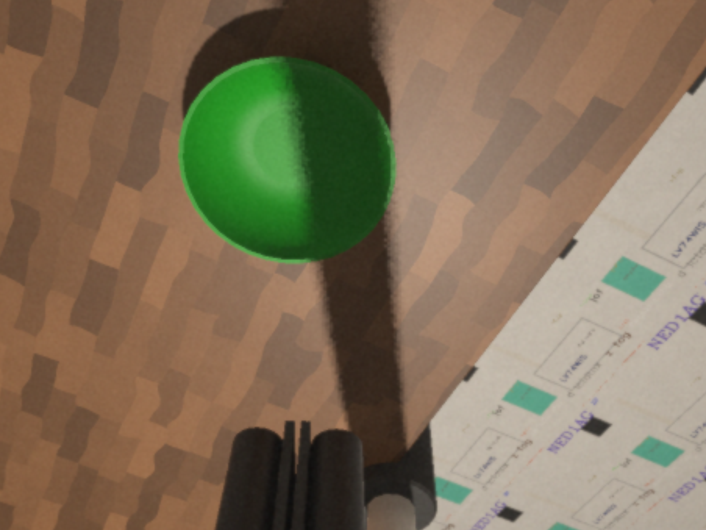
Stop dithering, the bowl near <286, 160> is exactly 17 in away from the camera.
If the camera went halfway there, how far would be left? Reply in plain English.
Going by the figure you gave, it's 8.5 in.
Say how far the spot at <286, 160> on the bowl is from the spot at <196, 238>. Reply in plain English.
It comes to 3.9 in.
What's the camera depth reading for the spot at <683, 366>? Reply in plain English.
It's 58.1 in away.
